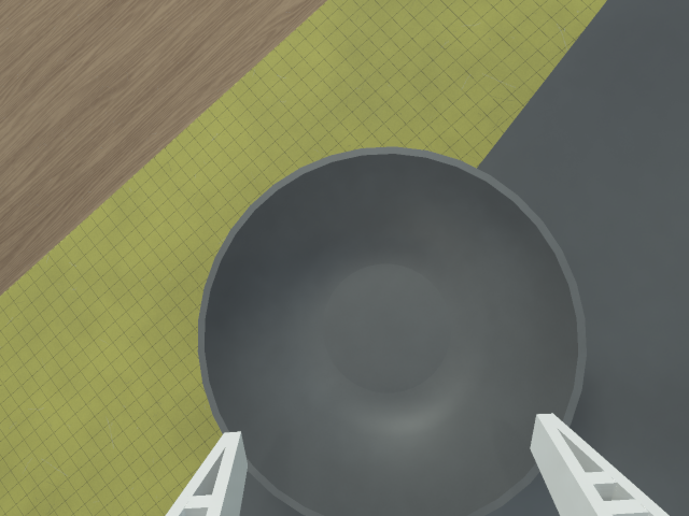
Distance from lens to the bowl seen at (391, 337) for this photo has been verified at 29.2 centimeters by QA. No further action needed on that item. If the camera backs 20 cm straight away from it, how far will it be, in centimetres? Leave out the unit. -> 49.2
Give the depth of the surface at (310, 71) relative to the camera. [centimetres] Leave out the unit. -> 31.9
